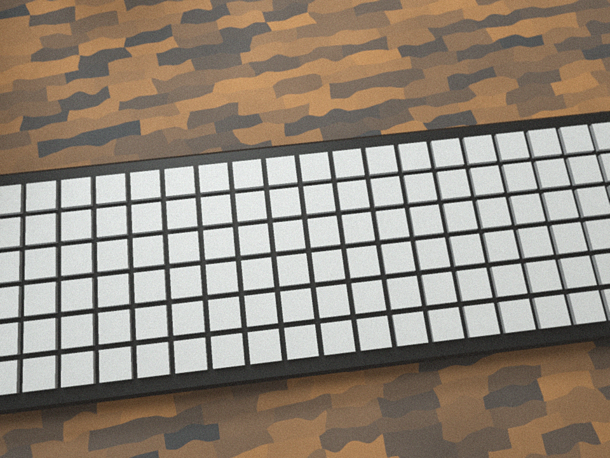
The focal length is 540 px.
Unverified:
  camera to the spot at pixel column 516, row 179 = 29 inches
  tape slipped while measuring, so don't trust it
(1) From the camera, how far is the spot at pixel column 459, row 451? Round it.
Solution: 11 inches
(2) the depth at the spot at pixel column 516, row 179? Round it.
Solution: 12 inches
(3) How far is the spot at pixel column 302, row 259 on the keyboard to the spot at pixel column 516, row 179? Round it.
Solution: 5 inches
